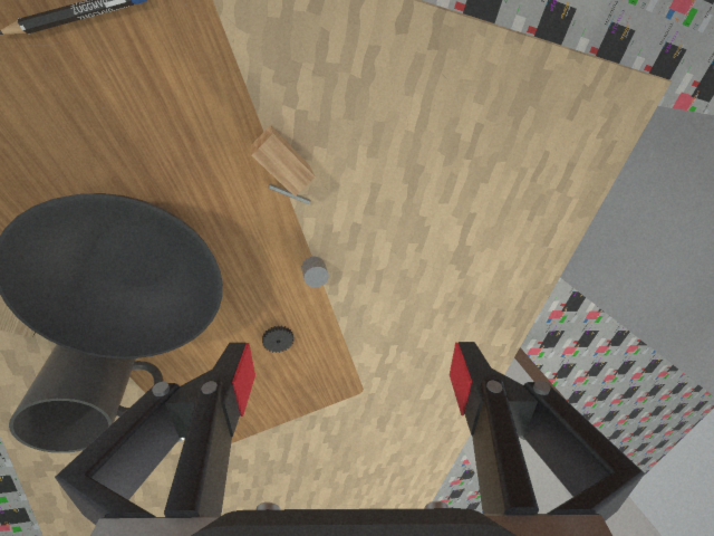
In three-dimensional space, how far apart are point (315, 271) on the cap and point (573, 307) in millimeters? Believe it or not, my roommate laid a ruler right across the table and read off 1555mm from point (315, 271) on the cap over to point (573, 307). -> 1555mm
